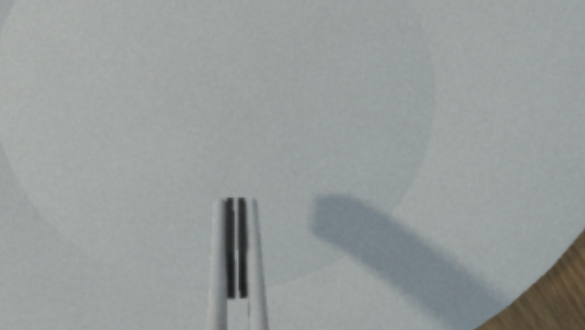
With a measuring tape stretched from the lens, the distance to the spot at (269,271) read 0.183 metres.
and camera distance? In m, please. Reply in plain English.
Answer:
It's 0.183 metres, as stated.
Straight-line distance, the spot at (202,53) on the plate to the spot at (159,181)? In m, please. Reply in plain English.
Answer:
Straight line: 0.052 metres.
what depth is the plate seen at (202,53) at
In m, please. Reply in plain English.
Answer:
0.13 metres.
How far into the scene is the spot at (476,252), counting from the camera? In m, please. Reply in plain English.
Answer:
It's 0.176 metres away.
